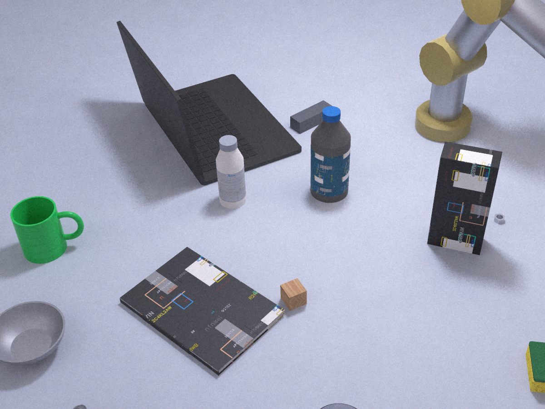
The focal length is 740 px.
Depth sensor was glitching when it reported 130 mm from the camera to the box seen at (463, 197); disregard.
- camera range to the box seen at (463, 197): 1149 mm
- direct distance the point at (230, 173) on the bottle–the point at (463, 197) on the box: 385 mm
